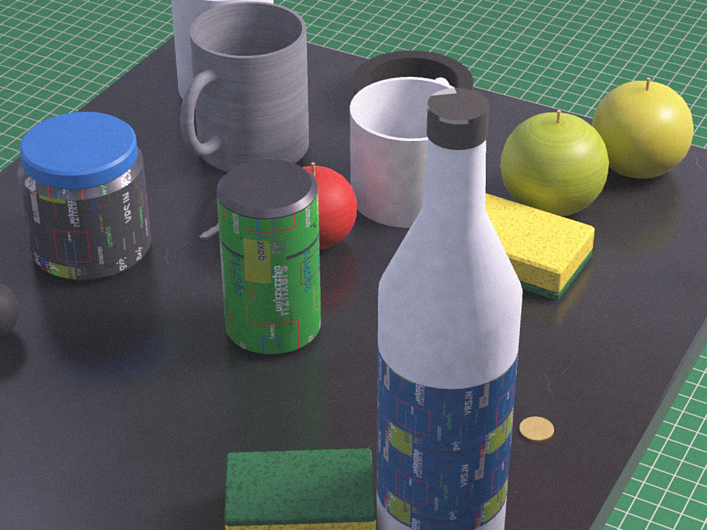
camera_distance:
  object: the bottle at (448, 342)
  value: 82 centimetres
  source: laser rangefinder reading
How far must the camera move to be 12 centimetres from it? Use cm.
70 centimetres

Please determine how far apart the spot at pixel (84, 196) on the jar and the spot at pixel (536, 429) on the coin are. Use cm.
35.1 centimetres

